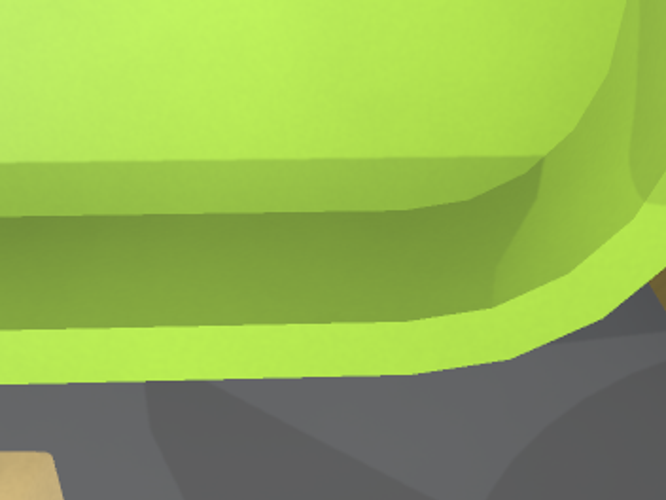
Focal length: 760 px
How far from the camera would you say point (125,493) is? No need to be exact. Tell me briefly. Looks like 12 centimetres.
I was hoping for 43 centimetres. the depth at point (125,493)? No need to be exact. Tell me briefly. Maybe 12 centimetres.
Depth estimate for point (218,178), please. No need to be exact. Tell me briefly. 9 centimetres, roughly.
